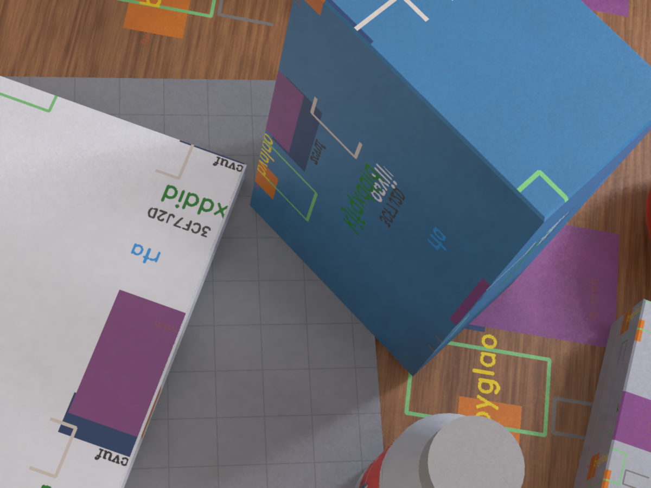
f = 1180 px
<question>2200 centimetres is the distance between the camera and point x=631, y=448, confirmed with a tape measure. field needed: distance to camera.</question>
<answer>Roughly 43.5 centimetres. The 2200 centimetres figure must have the wrong number or unit.</answer>
